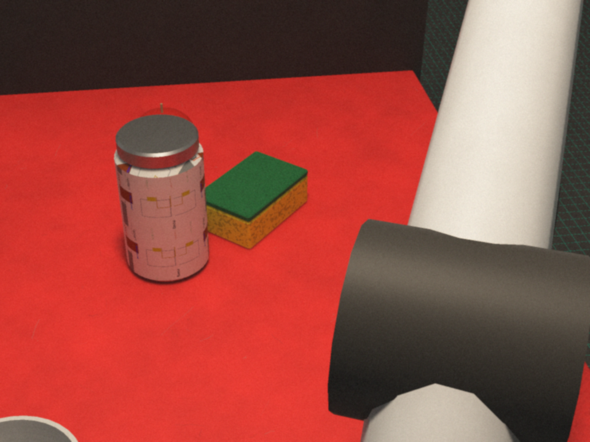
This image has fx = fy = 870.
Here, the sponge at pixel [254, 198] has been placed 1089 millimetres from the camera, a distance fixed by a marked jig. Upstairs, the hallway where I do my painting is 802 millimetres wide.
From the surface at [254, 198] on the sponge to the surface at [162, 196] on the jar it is 164 millimetres.
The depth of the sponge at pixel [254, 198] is 1089 millimetres.
